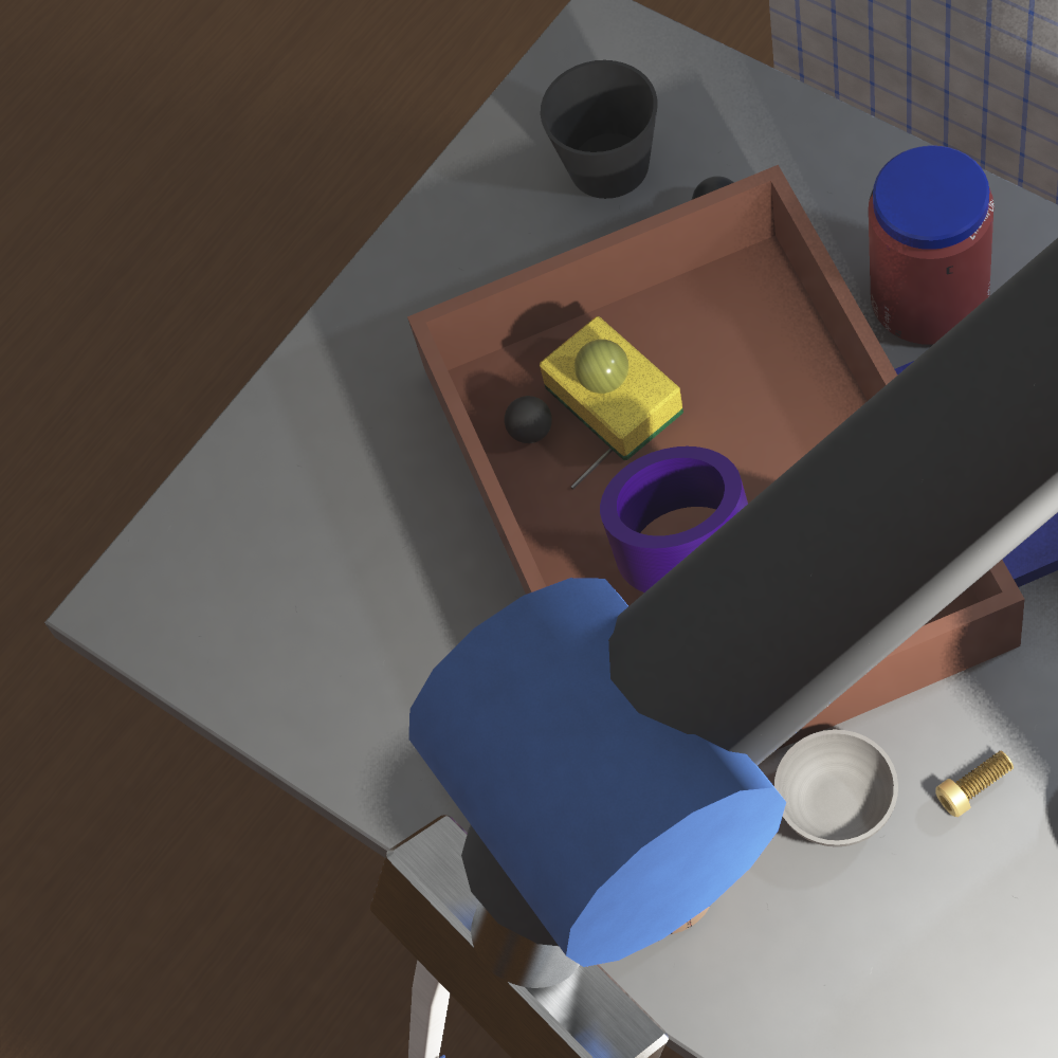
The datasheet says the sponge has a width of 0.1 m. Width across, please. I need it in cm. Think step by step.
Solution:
Real span ≈ 10.0 cm (your figure)
Answer: 10.0 cm
